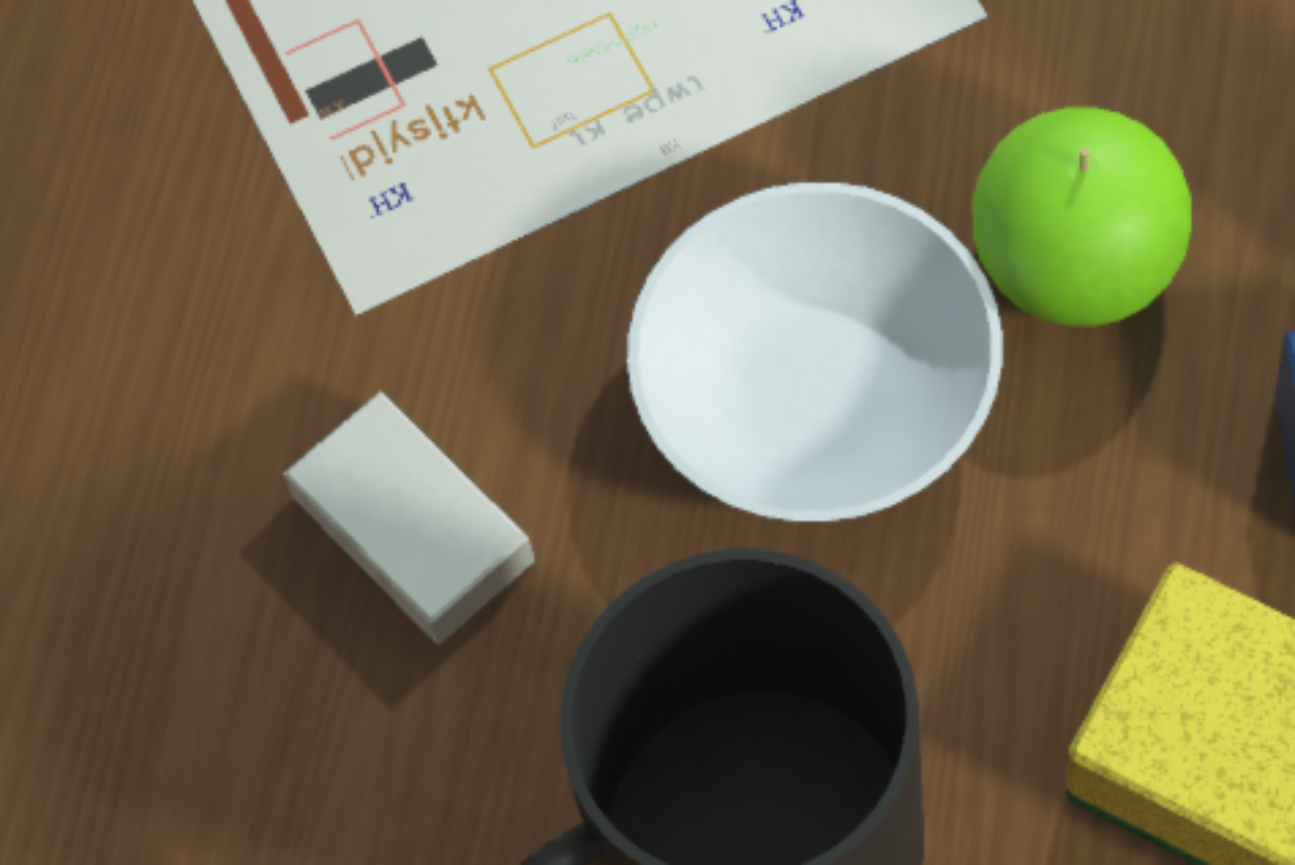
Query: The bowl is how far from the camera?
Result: About 1.089 metres
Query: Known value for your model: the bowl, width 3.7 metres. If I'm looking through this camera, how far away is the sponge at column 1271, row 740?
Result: About 0.997 metres
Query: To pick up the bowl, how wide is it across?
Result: That 3.7 metres doesn't fit this picture. I'd estimate 0.105 metres.
